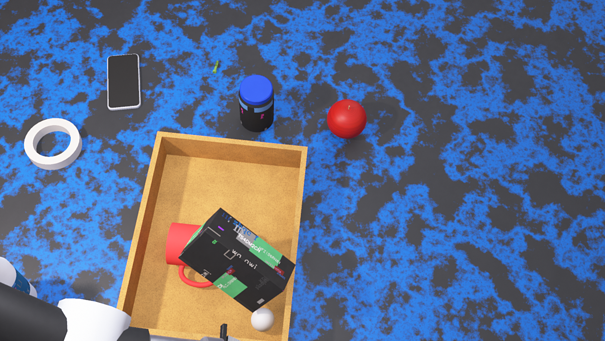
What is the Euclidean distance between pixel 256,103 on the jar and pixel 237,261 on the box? 0.358m
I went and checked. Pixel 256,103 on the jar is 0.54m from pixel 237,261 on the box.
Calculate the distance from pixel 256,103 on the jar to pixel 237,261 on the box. 0.54m
